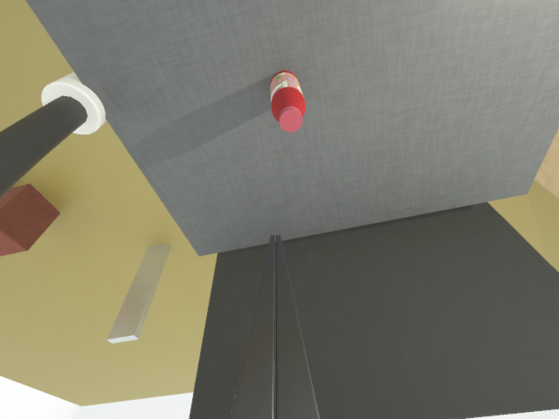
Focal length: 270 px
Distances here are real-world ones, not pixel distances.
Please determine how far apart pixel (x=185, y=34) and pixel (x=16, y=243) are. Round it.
180 cm.
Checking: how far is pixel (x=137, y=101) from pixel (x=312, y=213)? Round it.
43 cm.
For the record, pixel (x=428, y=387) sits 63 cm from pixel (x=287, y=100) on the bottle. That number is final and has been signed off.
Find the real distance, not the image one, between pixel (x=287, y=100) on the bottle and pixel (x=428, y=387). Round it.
63 cm.
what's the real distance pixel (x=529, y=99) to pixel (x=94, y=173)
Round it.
209 cm.
